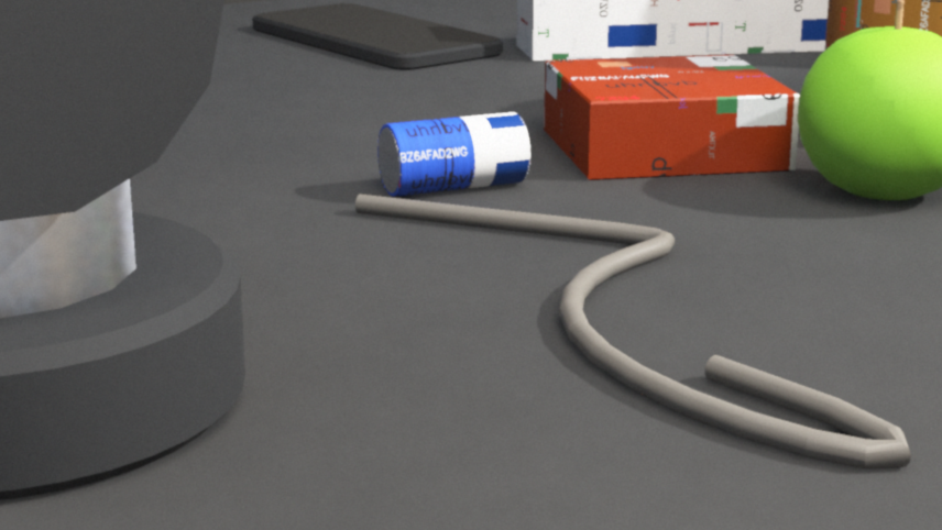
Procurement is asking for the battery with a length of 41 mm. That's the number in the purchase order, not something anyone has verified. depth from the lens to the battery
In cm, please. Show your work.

True size ≈ 5.4 cm
Opposite edges: (379, 161), (529, 145)
Size in the image = √((529 - 379)² + (161 - 145)²) = 151 px
Focal length ≈ 1670 px
Distance = focal length · true size / size in the image = 1670 · 5.4 / 151 = 59.7 cm
